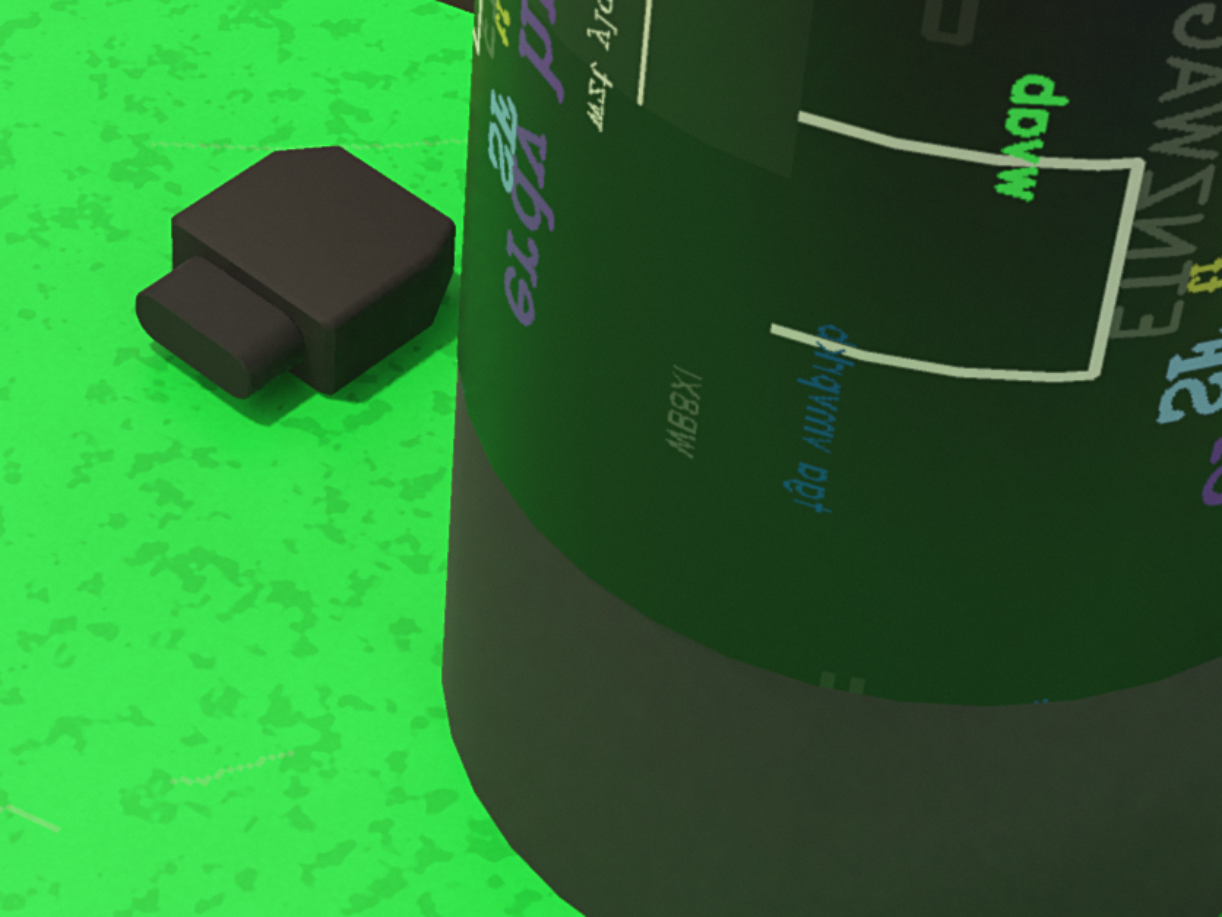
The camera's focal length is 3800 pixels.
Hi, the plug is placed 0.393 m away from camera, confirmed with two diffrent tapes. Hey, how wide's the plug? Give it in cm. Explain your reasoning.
Depth = 39.3 cm (as stated)
Opposite edges: (188, 206), (401, 346)
Size in the image = sqrt((401 - 188)**2 + (346 - 206)**2) = 255 px
Real size = depth * size in the image / focal length = 39.3 * 255 / 3800 = 2.6 cm
